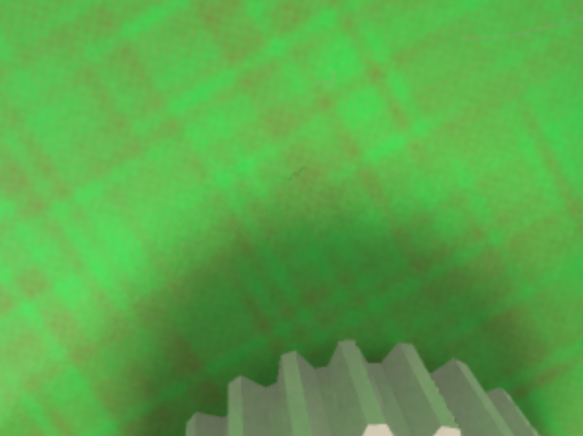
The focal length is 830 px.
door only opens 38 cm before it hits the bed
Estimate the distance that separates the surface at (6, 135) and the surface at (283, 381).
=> 5 cm.
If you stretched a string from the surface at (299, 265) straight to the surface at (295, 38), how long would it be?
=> 3 cm.
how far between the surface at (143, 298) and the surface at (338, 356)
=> 3 cm.
